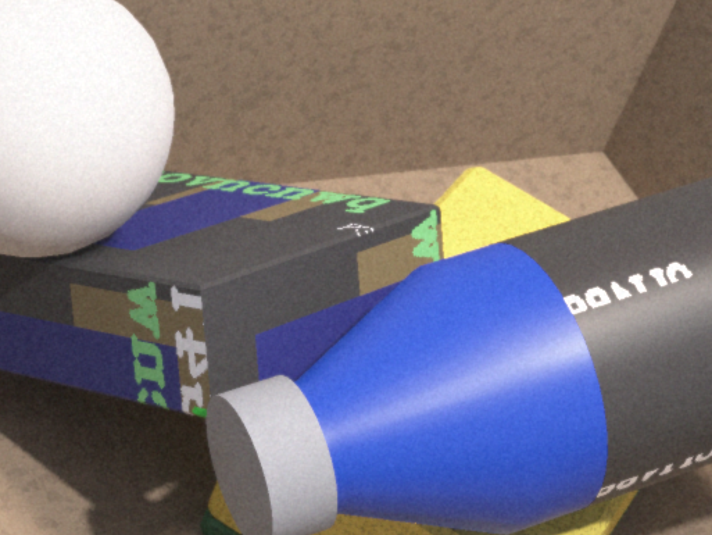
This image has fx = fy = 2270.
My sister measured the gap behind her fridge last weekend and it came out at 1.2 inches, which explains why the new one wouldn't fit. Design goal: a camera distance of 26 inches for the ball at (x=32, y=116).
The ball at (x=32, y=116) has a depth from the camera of 17 inches.
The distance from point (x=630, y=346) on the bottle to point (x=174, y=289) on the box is 3 inches.
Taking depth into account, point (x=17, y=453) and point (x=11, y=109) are 4 inches apart.
